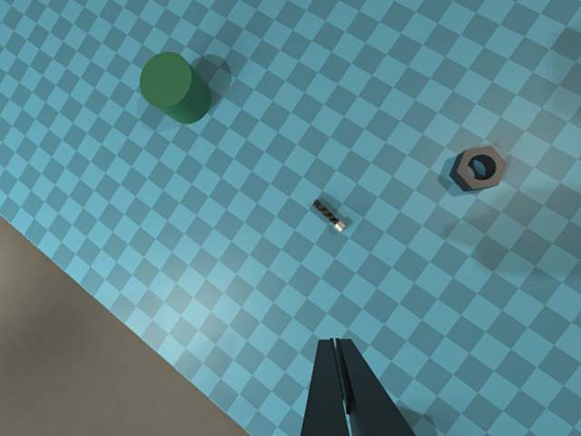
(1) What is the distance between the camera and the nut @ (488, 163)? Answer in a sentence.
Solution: The z-distance from the camera to the nut @ (488, 163) is 18.7 cm.
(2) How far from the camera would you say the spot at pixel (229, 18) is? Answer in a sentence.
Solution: The spot at pixel (229, 18) has a depth from the camera of 23 cm.
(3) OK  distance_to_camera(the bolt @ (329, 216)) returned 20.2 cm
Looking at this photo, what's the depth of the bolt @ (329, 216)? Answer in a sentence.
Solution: Measured from the camera, the bolt @ (329, 216) is 20.2 cm away.
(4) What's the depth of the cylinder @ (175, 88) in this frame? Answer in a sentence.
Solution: The cylinder @ (175, 88) is at a depth of 19.9 cm.
